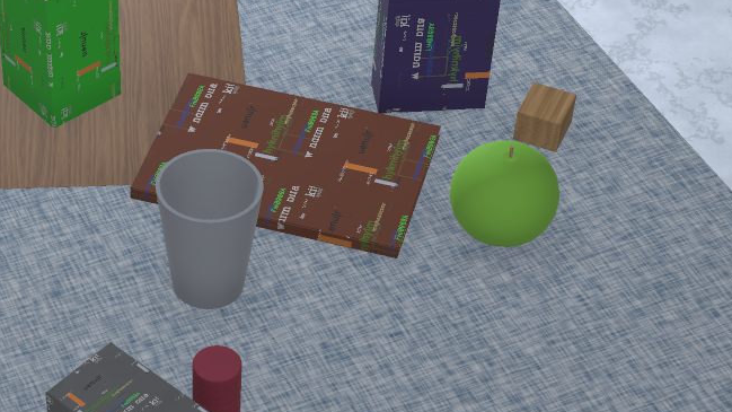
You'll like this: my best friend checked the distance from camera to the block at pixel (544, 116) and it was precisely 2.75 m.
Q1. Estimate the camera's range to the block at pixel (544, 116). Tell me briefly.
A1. The depth is 2.75 m.

